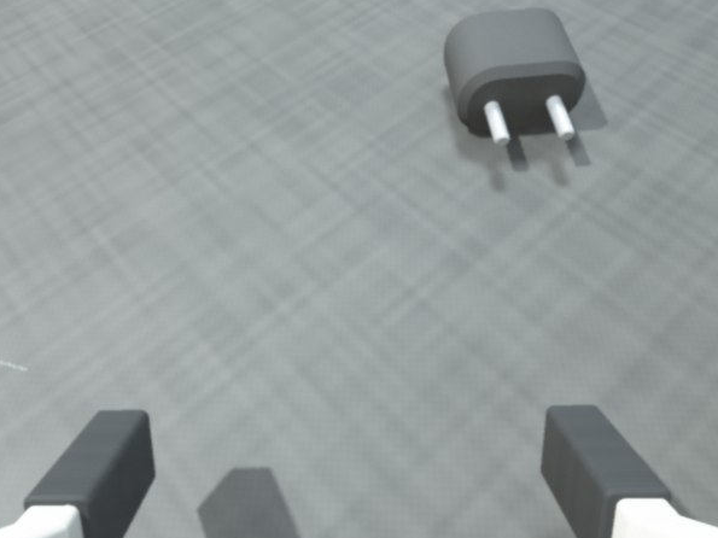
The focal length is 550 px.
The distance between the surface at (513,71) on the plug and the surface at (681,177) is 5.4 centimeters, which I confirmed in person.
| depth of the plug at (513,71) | 14.4 centimeters |
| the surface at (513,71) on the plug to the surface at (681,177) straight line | 5.4 centimeters |
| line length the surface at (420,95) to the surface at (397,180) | 3.6 centimeters |
